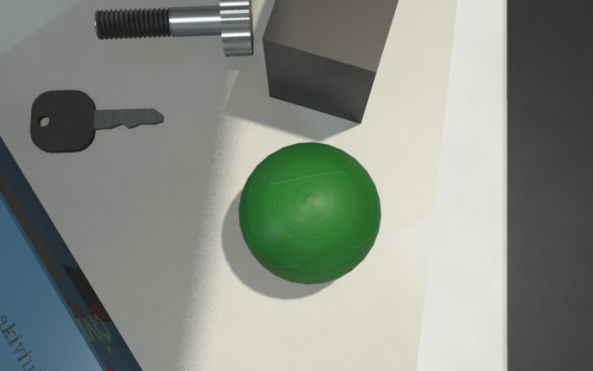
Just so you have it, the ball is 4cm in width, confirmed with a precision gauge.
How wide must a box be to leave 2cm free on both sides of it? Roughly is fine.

8cm

